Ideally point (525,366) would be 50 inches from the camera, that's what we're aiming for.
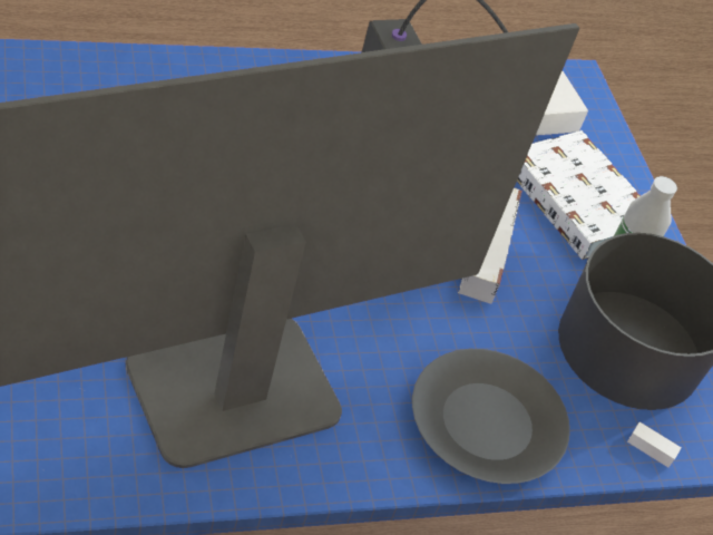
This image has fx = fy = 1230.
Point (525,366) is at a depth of 59.8 inches.
